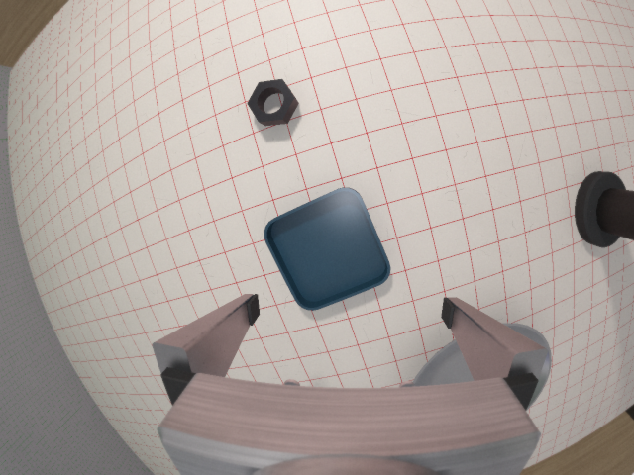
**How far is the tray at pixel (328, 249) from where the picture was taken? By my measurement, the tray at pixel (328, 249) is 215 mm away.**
215 mm.

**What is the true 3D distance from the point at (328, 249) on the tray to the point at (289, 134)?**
90 mm.

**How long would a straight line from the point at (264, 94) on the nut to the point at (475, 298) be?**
229 mm.

